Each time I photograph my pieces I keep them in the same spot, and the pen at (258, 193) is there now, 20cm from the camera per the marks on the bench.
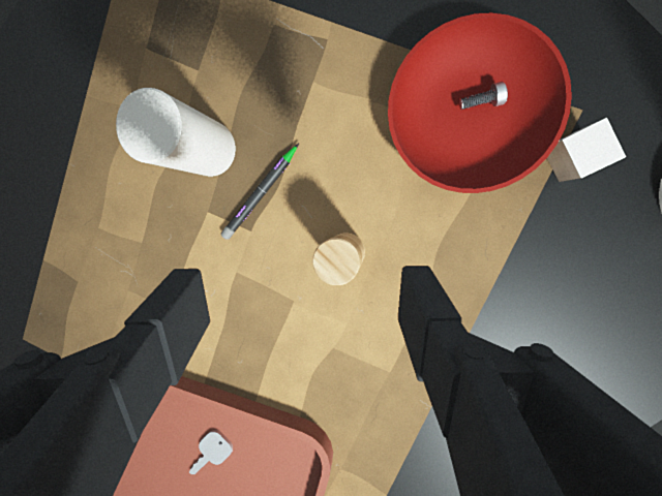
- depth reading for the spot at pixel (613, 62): 16.9cm.
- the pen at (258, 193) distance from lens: 20cm.
